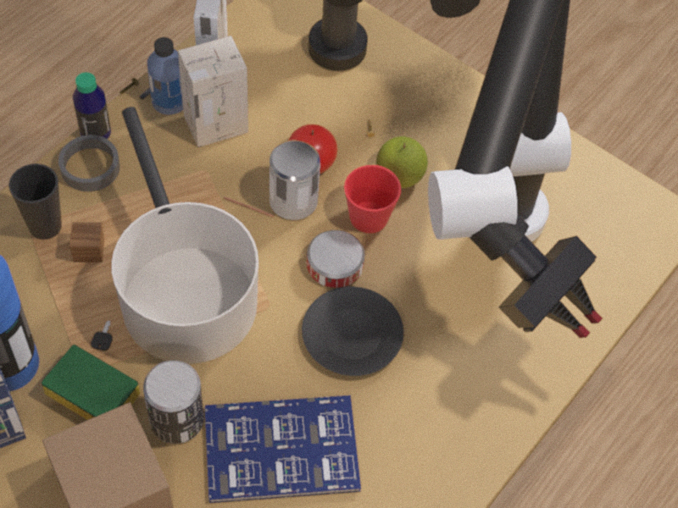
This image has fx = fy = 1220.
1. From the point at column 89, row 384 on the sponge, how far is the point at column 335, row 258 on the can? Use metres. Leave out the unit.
0.4
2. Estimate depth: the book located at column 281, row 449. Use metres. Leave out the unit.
1.65
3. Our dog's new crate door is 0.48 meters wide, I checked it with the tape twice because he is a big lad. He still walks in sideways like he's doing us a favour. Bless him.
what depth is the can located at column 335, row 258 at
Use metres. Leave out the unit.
1.79
